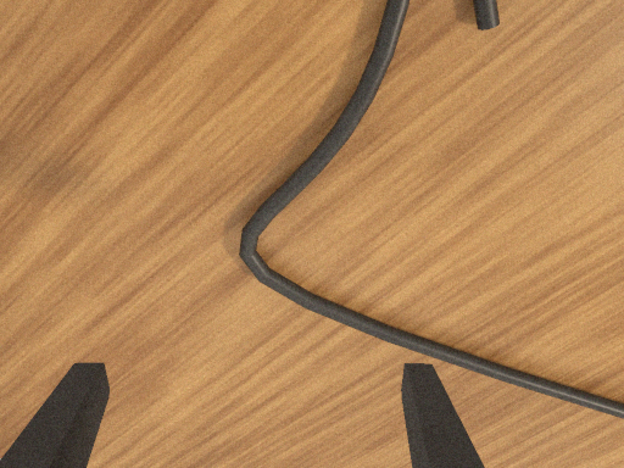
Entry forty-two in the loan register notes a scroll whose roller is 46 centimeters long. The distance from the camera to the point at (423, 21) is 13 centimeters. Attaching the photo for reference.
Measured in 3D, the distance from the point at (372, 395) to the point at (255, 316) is 5 centimeters.
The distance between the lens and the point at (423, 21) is 13 centimeters.
